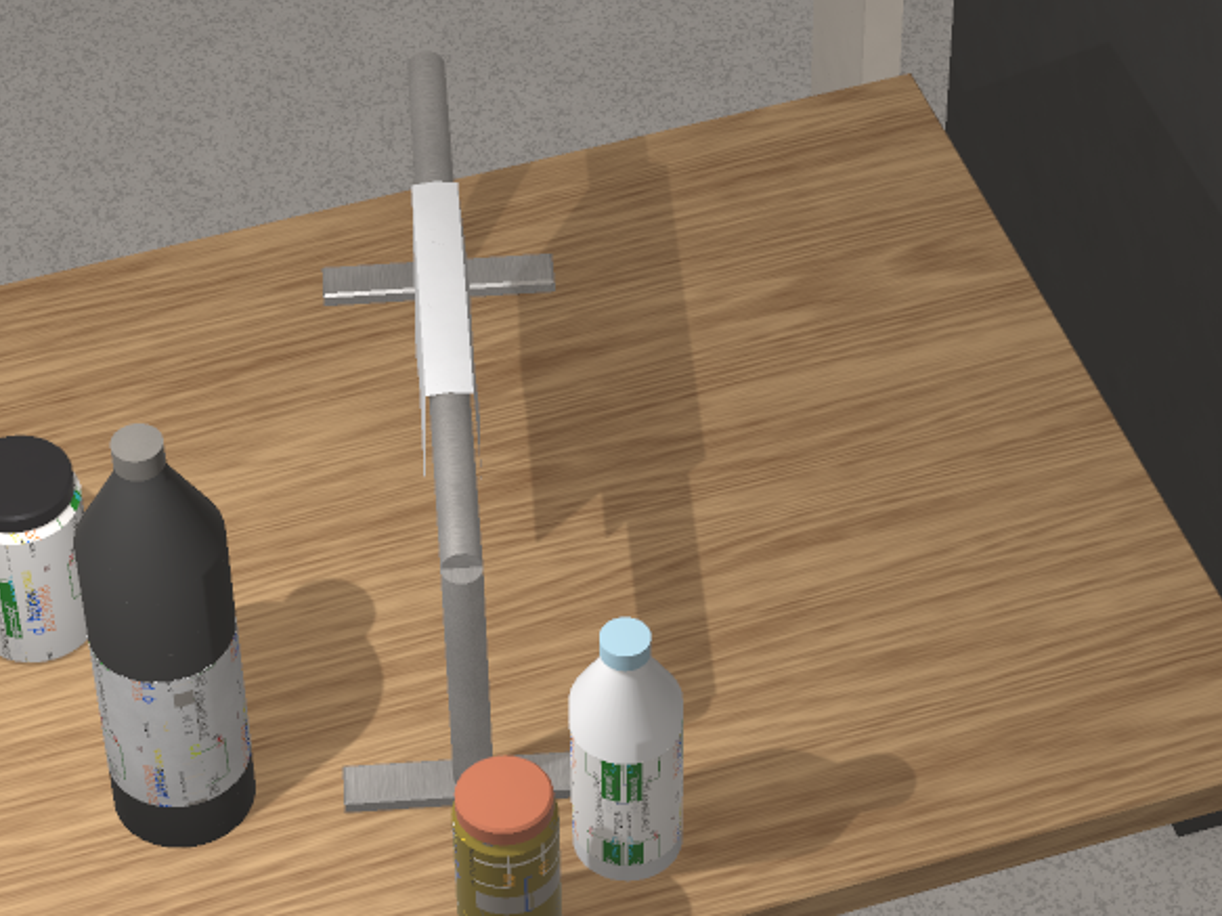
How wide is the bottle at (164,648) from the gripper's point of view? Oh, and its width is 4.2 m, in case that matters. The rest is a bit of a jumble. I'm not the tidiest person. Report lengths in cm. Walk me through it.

4.2 m can't be right, so I'll go by the picture.
Distance from the camera ≈ 234.6 cm
Edge pixels: (88, 644), (236, 626)
Apparent span = sqrt((236 - 88)^2 + (644 - 626)^2) = 149 px
Focal length ≈ 4030 px
Physical span = distance from the camera * apparent span / focal length = 234.6 * 149 / 4030 = 8.7 cm
